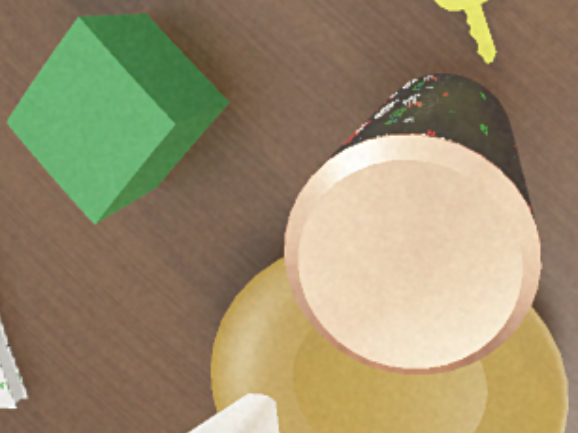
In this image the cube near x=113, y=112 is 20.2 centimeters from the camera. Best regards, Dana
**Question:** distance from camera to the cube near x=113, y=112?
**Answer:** 20.2 centimeters from the camera.

